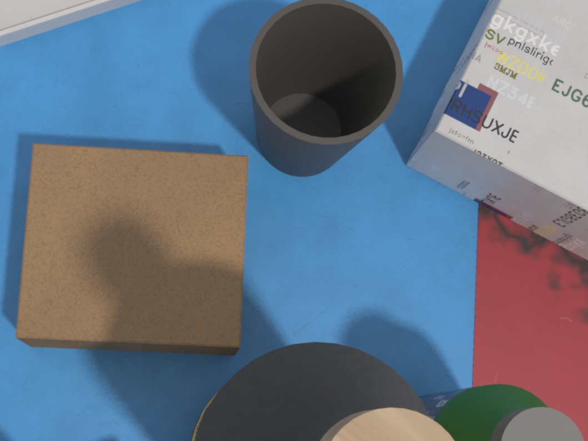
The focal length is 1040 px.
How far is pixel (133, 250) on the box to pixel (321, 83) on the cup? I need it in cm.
13 cm
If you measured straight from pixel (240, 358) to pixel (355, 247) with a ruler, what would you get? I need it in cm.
8 cm
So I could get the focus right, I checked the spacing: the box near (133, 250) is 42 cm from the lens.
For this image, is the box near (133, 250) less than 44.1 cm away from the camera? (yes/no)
Yes
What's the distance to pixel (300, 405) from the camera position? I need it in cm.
25.4 cm
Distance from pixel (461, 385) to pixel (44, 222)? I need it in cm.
19.7 cm
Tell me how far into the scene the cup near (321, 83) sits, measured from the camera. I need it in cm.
47.2 cm
